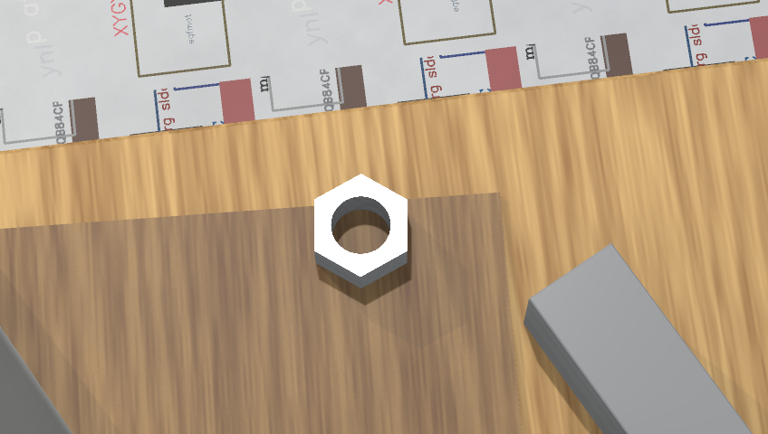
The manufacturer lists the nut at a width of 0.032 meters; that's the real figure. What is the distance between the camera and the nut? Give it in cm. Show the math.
Real span ≈ 3.2 cm, as given
Endpoints: (314, 231), (407, 231)
Span in pixels = 407 − 314 = 93 px
Focal length ≈ 2490 px
Depth = focal length × real span / span in pixels = 2490 × 3.2 / 93 = 85.7 cm
